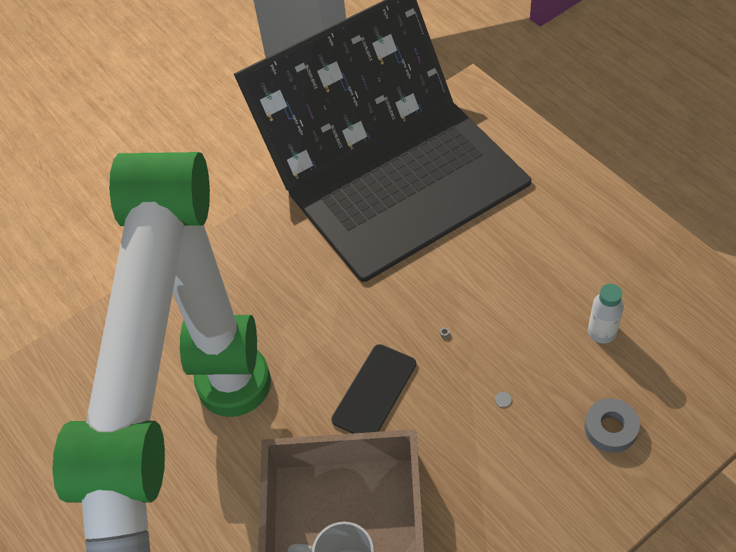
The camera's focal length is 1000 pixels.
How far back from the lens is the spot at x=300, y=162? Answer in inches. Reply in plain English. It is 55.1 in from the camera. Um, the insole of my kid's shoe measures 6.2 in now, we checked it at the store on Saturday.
It's 55.1 in.
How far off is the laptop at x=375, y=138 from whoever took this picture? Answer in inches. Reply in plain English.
56.7 in from the camera.
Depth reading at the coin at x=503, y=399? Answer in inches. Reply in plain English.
It's 47.2 in away.
